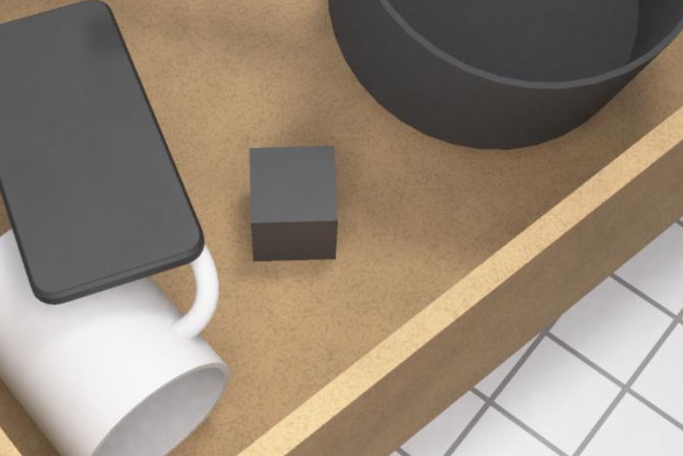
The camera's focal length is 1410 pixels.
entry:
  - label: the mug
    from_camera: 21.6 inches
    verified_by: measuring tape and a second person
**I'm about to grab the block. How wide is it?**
About 1.5 inches.

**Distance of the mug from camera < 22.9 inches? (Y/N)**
Y.

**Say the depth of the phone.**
About 22.6 inches.

